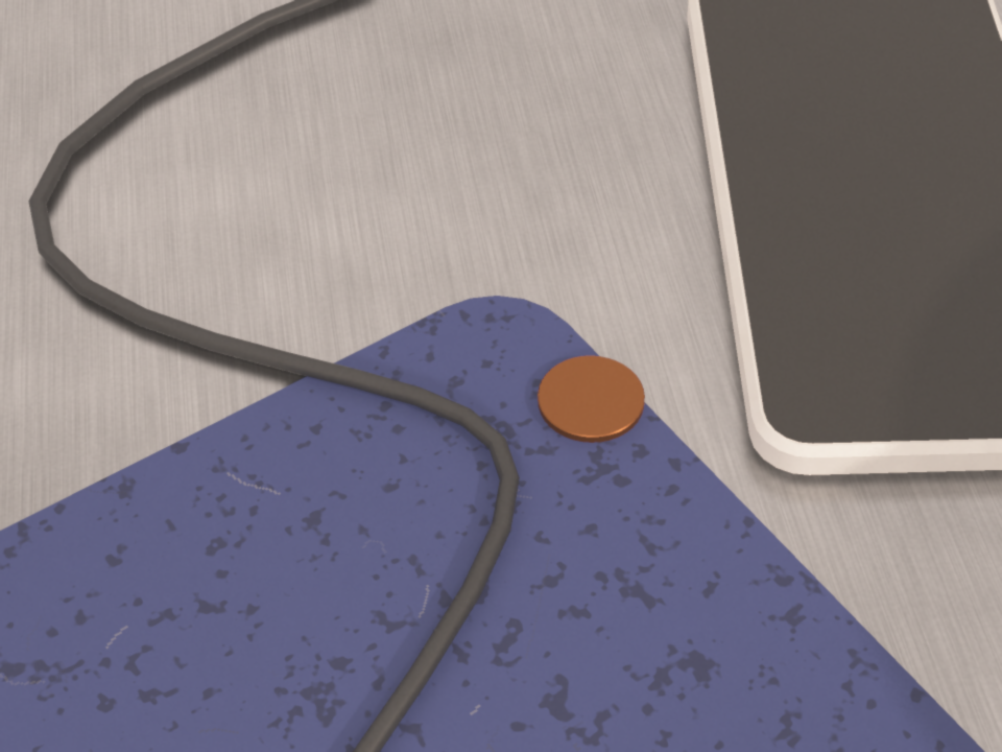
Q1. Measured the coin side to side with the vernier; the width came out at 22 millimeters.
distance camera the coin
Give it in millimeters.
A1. 355 mm

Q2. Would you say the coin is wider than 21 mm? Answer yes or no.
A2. yes

